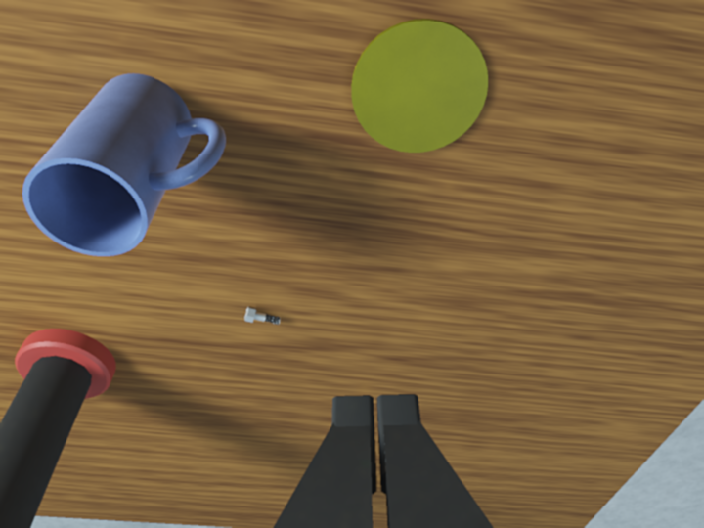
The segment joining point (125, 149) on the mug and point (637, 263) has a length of 0.416 metres.
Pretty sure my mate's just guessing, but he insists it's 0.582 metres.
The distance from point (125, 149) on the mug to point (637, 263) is 0.416 metres.
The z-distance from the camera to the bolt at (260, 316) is 0.503 metres.
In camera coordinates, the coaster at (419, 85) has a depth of 0.366 metres.
